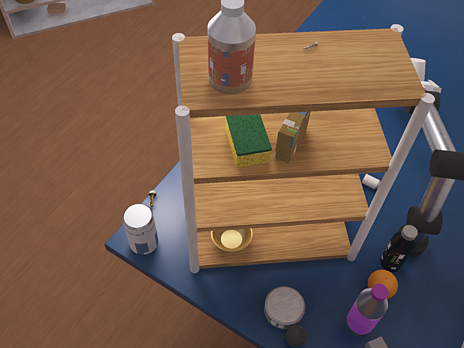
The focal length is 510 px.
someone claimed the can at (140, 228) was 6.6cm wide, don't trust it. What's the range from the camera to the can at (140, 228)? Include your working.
Real size ≈ 6.2 cm
Edges: (126, 233), (155, 224)
Apparent size = sqrt((155 - 126)^2 + (233 - 224)^2) = 30 px
Distance from the camera = focal length * real size / apparent size = 510 * 6.2 / 30 = 105.4 cm
